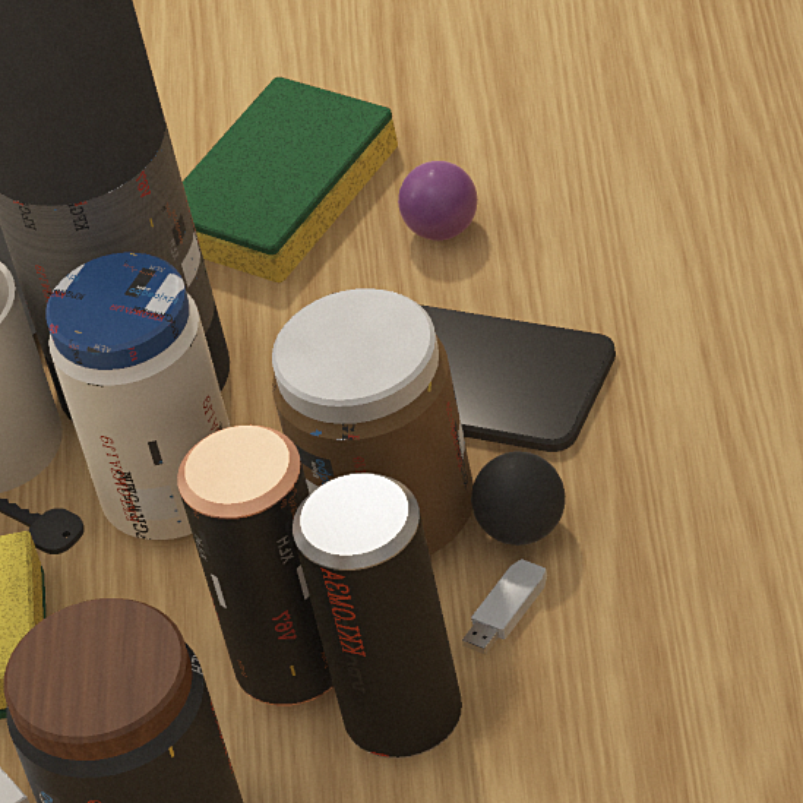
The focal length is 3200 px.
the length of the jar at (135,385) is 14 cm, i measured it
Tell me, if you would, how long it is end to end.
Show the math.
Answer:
True size ≈ 14.0 cm, as given
There's nothing to calculate: the length is 14.0 cm.
